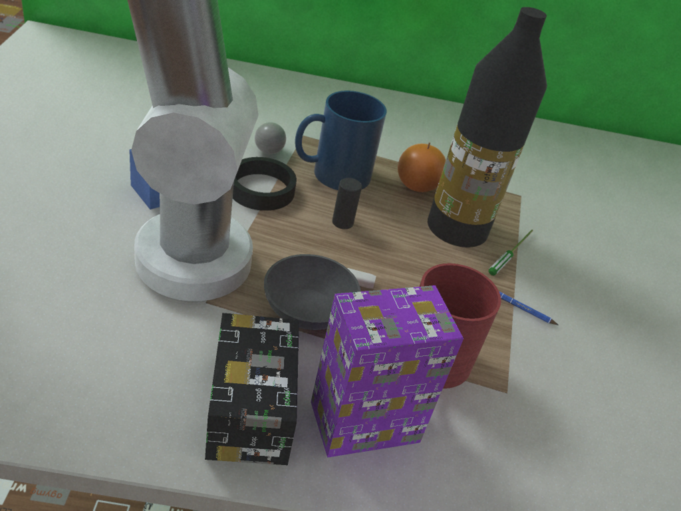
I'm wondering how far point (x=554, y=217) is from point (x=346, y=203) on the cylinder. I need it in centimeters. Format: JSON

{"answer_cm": 34.1}

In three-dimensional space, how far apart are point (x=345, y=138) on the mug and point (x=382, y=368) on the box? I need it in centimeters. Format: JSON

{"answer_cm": 43.5}

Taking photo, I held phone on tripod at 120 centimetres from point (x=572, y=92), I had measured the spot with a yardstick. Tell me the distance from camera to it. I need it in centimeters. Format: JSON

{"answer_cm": 120}

